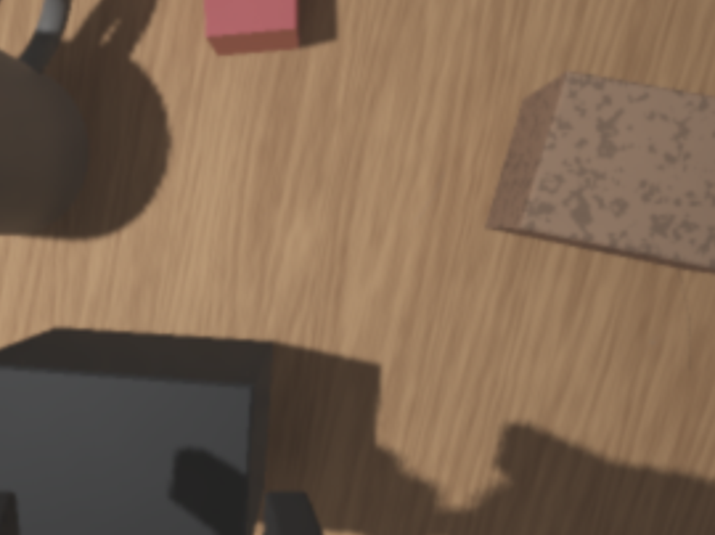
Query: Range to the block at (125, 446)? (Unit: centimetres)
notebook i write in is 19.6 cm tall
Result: 21 centimetres.
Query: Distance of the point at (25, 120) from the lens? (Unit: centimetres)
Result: 22.4 centimetres.
